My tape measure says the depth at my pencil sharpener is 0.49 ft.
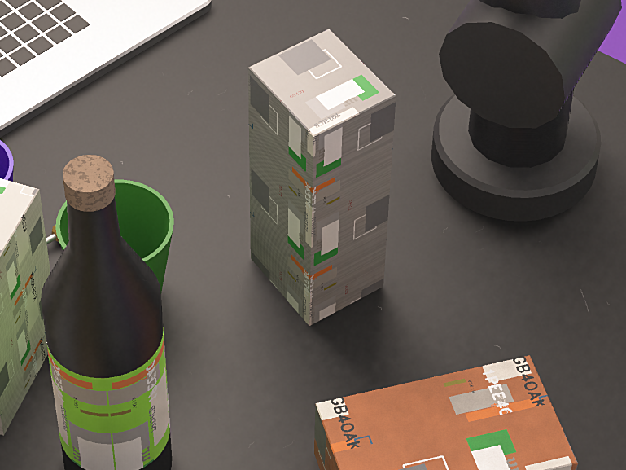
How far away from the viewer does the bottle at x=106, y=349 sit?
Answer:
4.1 ft
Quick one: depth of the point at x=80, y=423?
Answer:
4.3 ft
